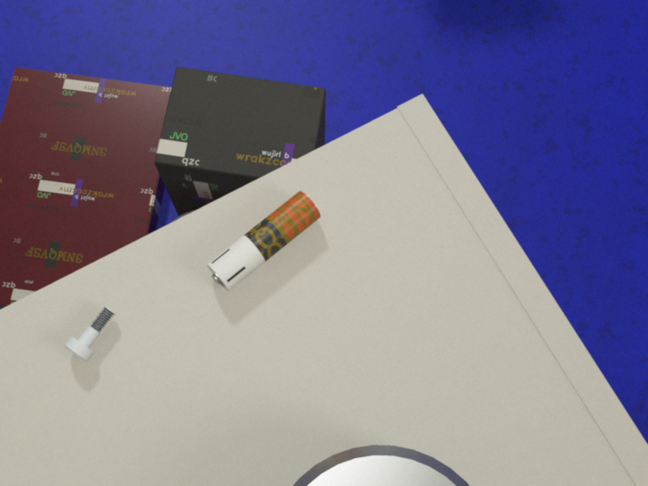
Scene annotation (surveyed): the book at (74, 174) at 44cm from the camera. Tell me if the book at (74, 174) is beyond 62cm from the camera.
No
